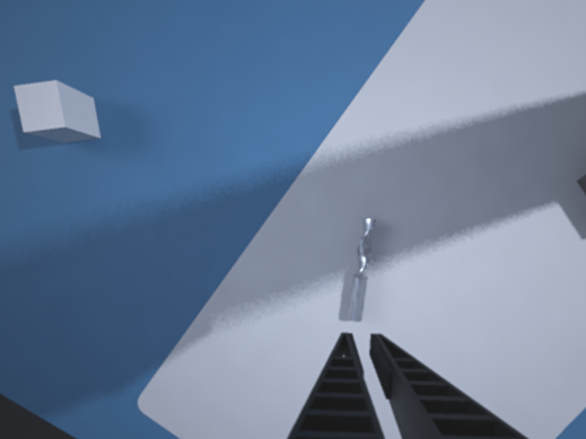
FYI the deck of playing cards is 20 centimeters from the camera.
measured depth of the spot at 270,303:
25 centimeters
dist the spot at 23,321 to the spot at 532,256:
48 centimeters
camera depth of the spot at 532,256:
22 centimeters
